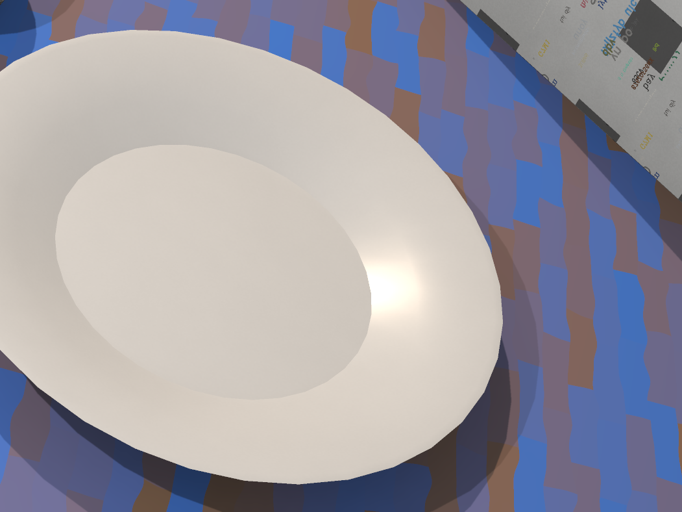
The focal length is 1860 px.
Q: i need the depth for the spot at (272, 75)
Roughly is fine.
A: 67 centimeters
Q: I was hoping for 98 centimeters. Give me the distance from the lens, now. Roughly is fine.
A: 67 centimeters
